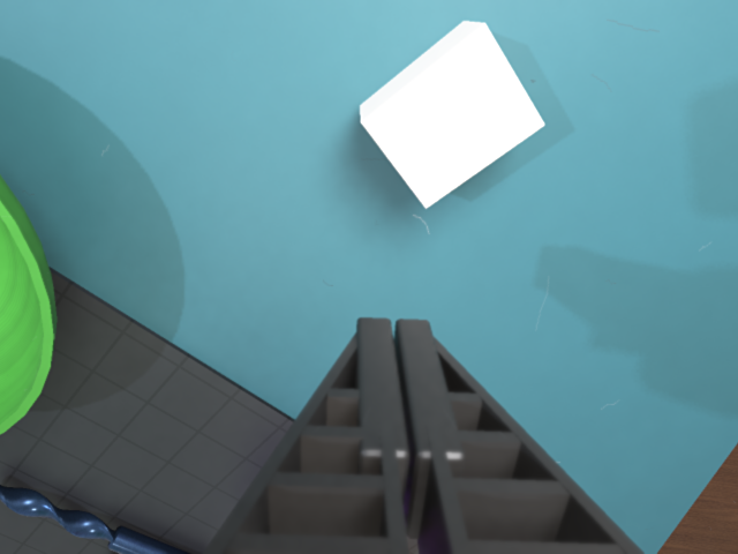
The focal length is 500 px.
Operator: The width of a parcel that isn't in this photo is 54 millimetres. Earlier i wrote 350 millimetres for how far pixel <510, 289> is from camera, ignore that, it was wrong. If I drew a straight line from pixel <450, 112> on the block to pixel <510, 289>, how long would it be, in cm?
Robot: 8.5
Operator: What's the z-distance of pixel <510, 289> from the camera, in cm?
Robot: 19.8
